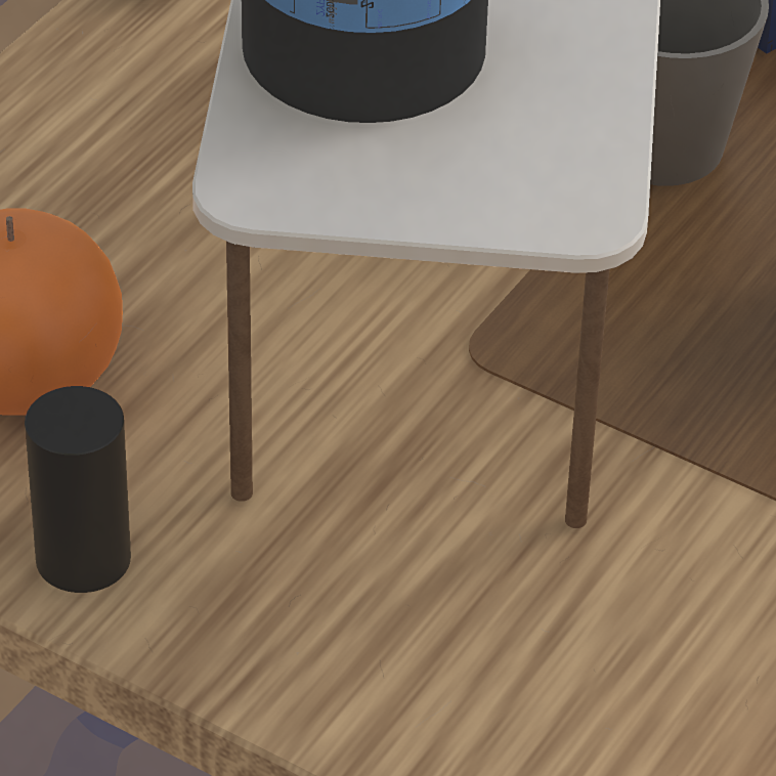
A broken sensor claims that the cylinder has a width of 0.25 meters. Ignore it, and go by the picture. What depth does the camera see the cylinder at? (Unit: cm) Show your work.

Physical size ≈ 3.4 cm
Opposite edges: (30, 491), (127, 486)
Size in the image = √((127 − 30)² + (491 − 486)²) = 97 px
Focal length ≈ 3270 px
Distance = focal length × physical size ÷ size in the image = 3270 × 3.4 ÷ 97 = 114.6 cm
